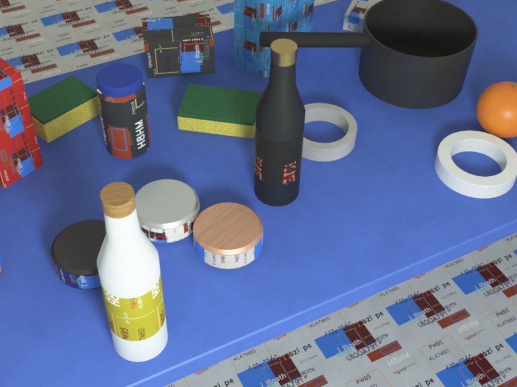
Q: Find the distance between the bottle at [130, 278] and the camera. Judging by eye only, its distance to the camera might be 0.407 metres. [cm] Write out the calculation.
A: Physical size ≈ 5.7 cm
Opposite edges: (99, 275), (159, 267)
Size in pixels = √((159 − 99)² + (275 − 267)²) = 61 px
Focal length ≈ 750 px
Depth = focal length × physical size / size in pixels = 750 × 5.7 / 61 = 70.1 cm
